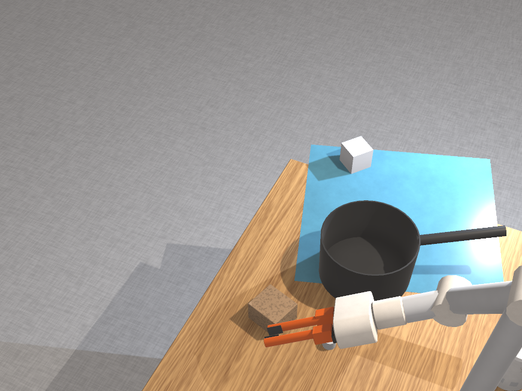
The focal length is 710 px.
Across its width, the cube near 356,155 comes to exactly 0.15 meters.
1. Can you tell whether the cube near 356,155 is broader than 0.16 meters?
no
